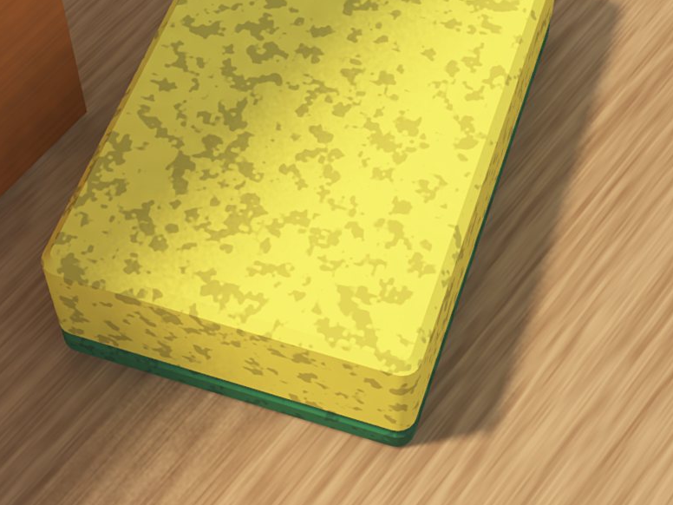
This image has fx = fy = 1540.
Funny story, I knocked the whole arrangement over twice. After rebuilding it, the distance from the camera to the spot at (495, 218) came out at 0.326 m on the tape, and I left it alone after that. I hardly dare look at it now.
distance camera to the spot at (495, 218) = 0.326 m.
